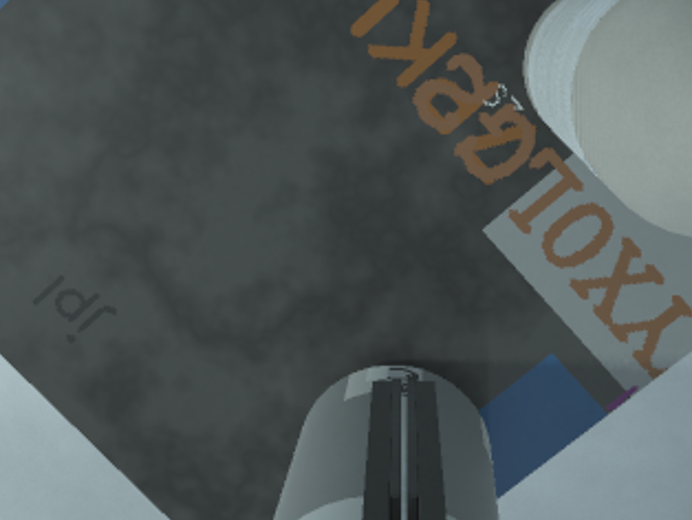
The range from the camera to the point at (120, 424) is 33 centimetres.
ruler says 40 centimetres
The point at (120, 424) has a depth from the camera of 40 centimetres.
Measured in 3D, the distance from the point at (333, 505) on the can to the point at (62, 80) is 21 centimetres.
